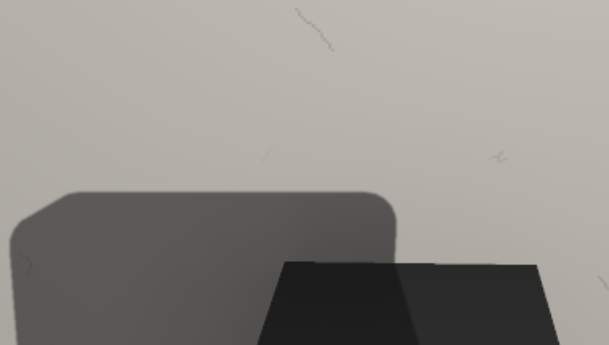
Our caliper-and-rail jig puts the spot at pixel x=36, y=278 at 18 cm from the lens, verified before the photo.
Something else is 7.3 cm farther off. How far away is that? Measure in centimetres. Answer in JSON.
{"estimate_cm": 25.3}
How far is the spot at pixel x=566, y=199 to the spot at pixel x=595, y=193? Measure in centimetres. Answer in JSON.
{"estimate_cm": 0.6}
